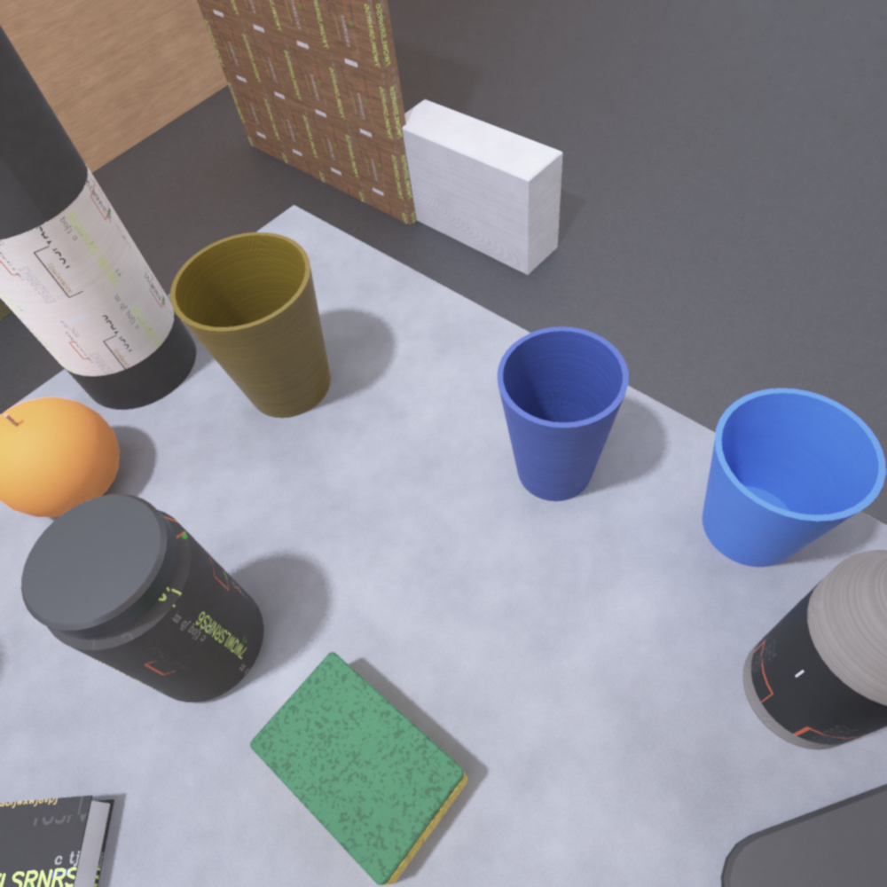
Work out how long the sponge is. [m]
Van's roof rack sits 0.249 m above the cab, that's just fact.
0.092

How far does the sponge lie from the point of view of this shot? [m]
0.308

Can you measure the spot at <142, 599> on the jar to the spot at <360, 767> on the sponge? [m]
0.13

